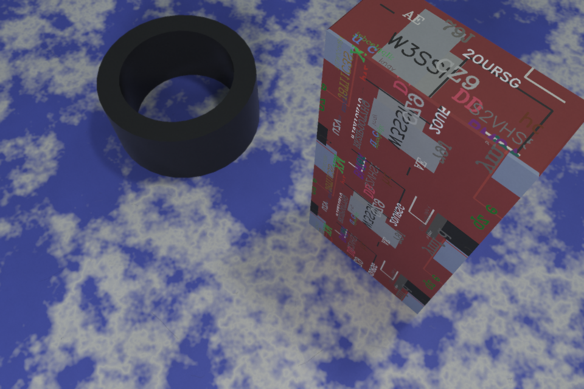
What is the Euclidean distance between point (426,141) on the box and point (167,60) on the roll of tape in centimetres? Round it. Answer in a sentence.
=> My estimate is 25 centimeters.
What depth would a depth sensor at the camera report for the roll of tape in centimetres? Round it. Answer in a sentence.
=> The depth is 40 centimeters.
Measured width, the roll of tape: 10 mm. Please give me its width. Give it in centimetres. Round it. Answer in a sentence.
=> I think there's been a mix-up: it looks like 10 centimeters, not 10 mm.
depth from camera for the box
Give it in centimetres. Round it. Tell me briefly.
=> About 20 centimeters from the camera.
